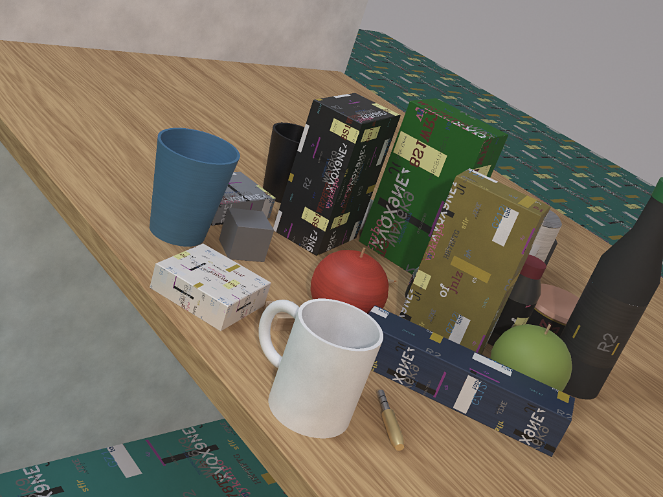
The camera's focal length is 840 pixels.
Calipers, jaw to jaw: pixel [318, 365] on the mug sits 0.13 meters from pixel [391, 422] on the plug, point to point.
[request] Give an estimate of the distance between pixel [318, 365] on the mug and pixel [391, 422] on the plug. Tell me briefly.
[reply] According to the information above, 0.13 meters.
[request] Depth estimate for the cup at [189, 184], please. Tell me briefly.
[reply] 1.072 meters.
